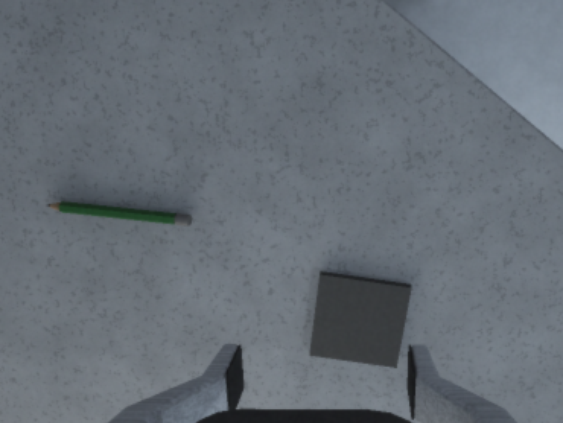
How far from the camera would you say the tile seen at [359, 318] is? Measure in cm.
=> approximately 42.3 cm
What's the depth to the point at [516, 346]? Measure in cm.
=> approximately 41.1 cm
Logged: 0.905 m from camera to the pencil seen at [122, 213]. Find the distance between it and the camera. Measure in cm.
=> 90.5 cm
